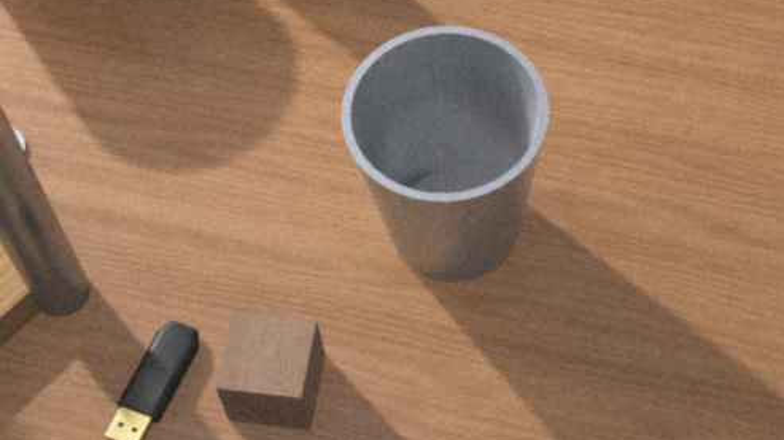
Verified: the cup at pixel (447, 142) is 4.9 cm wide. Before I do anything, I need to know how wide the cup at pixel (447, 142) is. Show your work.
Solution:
Actual span = 4.9 cm (given)
No estimate is needed, so the answer is 4.9 cm.
